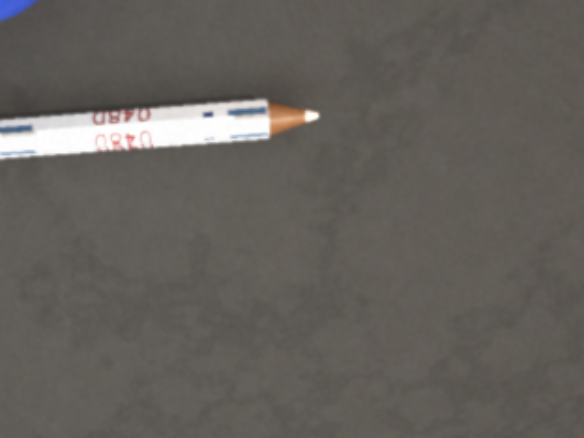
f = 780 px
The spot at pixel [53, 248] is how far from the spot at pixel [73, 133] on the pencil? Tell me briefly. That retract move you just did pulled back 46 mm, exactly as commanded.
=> About 33 mm apart.
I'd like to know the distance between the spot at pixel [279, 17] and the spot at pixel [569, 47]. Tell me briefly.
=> Roughly 63 mm.
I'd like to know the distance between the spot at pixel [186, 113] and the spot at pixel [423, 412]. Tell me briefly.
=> About 104 mm.
